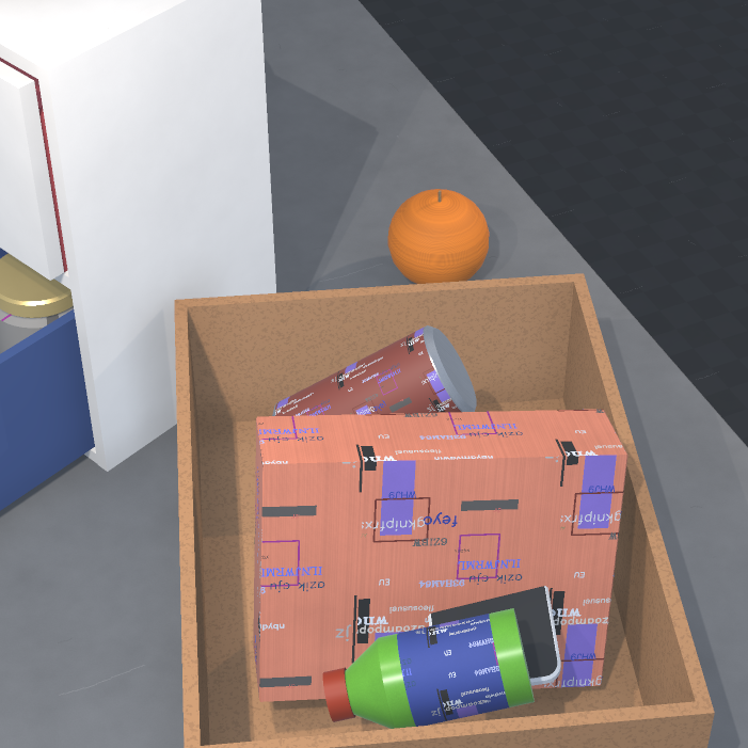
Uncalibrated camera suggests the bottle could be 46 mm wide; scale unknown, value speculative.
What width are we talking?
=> 55 mm
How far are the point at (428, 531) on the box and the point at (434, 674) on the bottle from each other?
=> 95 mm
